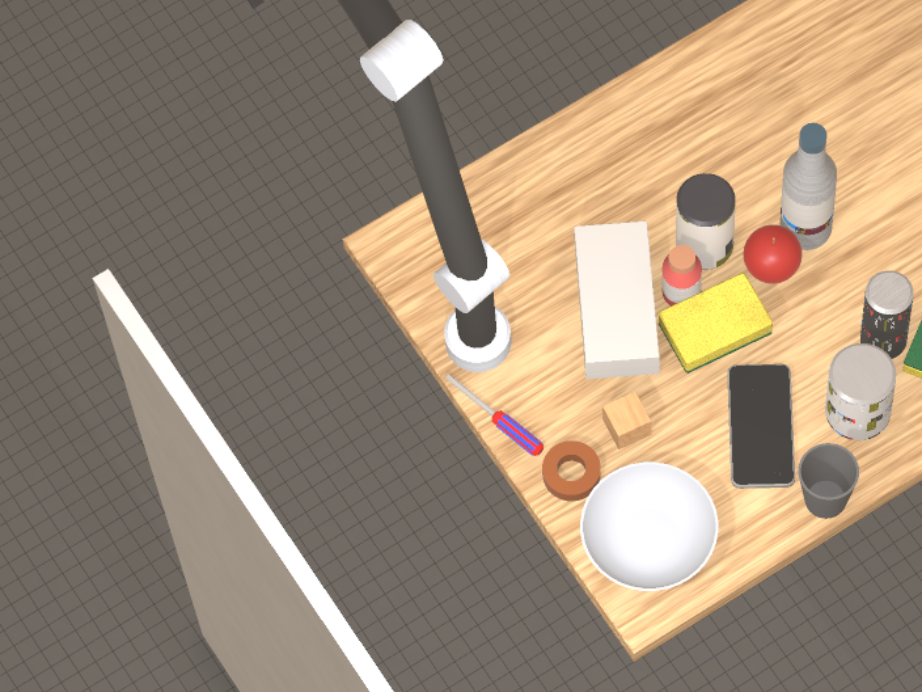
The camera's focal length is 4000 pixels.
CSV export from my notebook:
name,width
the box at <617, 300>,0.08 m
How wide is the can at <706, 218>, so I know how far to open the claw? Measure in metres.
0.06
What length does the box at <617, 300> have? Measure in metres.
0.17
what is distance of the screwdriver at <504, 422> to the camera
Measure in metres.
4.41
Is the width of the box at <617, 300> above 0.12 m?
Nope.
